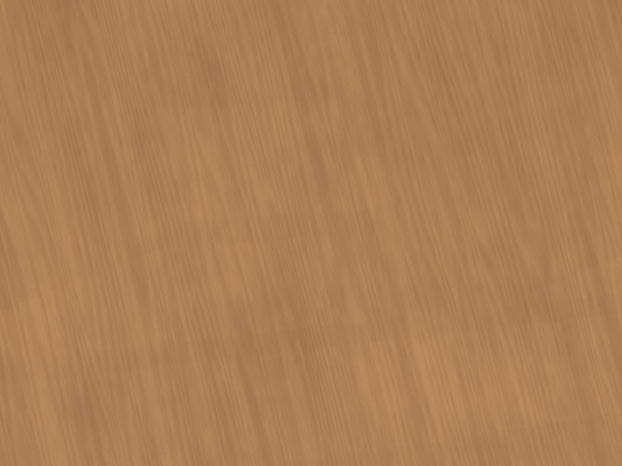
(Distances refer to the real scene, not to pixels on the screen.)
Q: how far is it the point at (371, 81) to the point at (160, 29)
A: Approximately 4.6 inches.
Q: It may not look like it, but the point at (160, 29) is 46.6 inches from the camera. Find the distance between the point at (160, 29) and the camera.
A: 46.6 inches.
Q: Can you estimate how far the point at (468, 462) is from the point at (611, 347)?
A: Approximately 3.8 inches.
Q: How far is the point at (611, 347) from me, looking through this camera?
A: Approximately 45.3 inches.
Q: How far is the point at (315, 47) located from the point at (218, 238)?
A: Approximately 4.5 inches.
